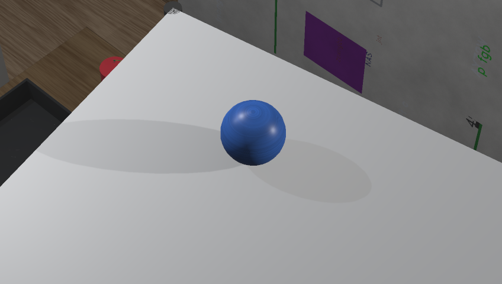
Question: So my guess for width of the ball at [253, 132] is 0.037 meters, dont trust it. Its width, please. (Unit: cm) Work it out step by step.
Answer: Depth ≈ 68.9 cm
Opposite edges: (220, 132), (285, 132)
Apparent size = 285 - 220 = 65 px
Focal length ≈ 1160 px
Actual size = depth * apparent size / focal length = 68.9 * 65 / 1160 = 3.9 cm
